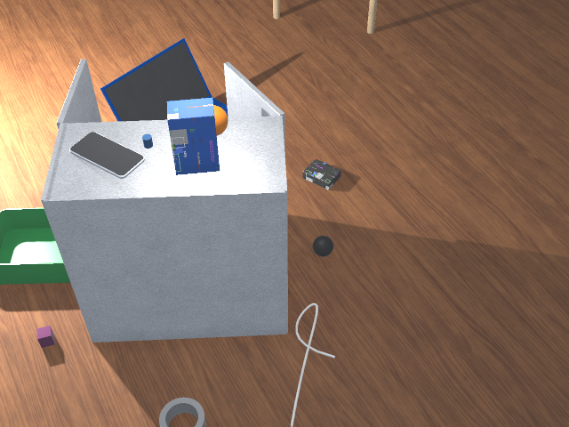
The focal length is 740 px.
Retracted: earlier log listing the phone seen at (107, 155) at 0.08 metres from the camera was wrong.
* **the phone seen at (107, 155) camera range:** 1.59 metres
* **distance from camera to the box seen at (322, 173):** 2.28 metres
